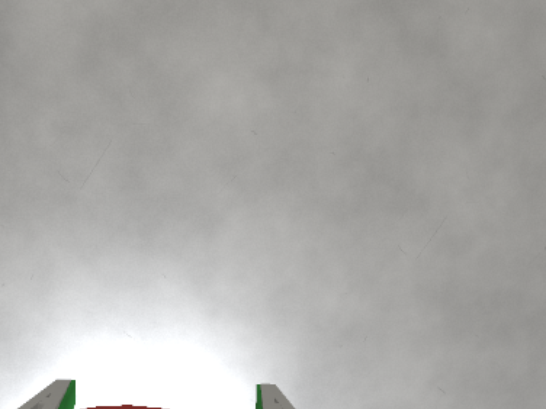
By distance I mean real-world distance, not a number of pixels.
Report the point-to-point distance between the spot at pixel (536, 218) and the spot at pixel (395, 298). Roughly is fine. Roughly 9cm in a straight line.
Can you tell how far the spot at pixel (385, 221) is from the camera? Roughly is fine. Close to 34cm.
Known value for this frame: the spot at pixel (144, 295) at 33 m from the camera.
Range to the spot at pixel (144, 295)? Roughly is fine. It looks closer to 33cm, so I'd double-check that 33 m.
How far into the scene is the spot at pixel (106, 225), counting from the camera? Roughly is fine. It's about 32cm away.
